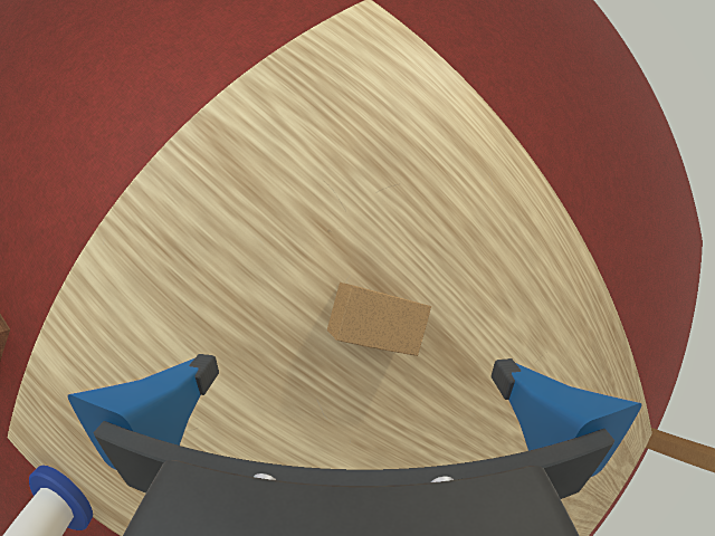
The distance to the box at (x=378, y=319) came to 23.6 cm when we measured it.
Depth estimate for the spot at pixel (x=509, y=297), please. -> 33 cm
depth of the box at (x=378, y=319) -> 23.6 cm
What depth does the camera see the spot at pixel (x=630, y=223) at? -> 156.8 cm
